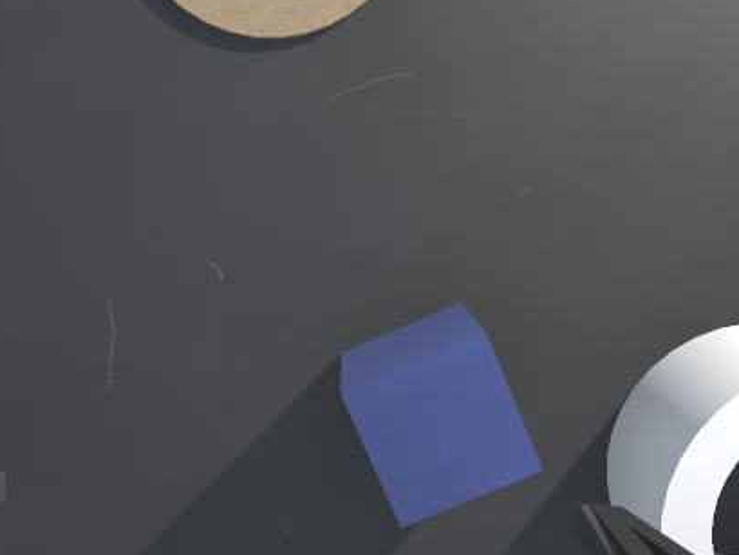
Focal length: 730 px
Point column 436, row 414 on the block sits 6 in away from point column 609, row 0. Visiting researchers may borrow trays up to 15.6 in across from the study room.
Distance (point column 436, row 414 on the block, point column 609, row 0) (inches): 6
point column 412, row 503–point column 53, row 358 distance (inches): 5.5
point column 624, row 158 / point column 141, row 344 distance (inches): 7.3
